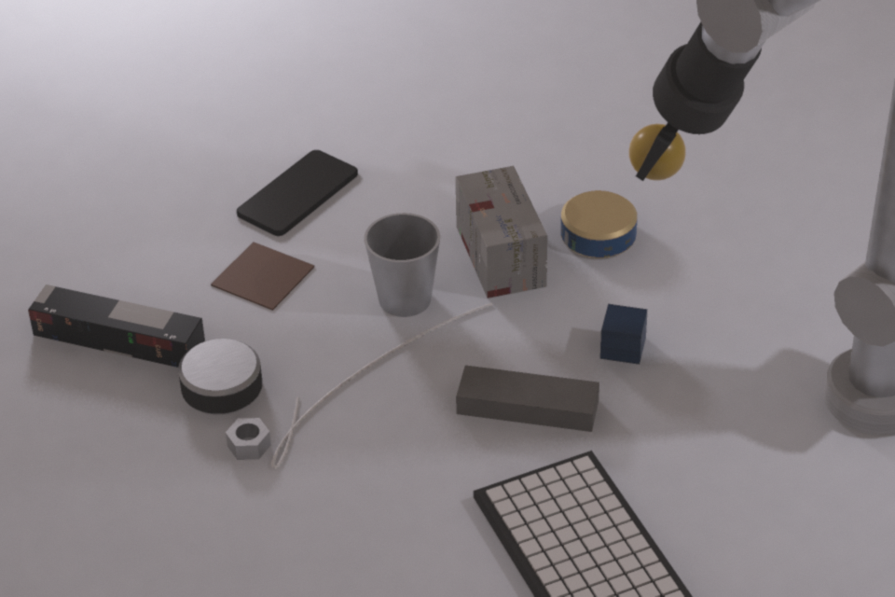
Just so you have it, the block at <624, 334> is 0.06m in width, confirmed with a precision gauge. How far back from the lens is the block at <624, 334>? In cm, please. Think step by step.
Physical size = 6.0 cm, as given
Edge pixels: (601, 330), (645, 337)
Size in the image = √((645 - 601)² + (337 - 330)²) = 45 px
Focal length ≈ 2060 px
Distance from the camera = focal length × physical size / size in the image = 2060 × 6.0 / 45 = 274.7 cm
